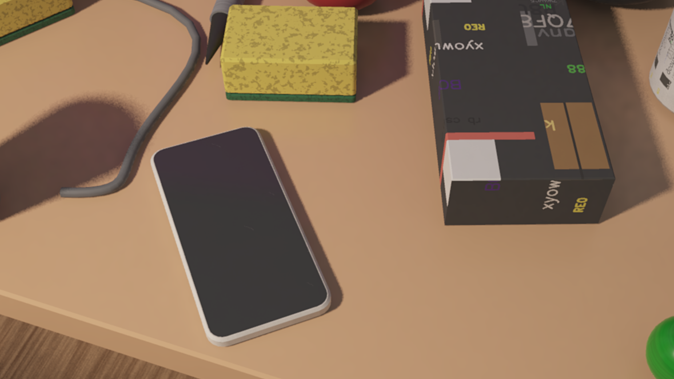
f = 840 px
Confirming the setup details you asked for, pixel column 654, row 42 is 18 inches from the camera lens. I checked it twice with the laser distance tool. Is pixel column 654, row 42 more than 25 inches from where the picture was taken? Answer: No
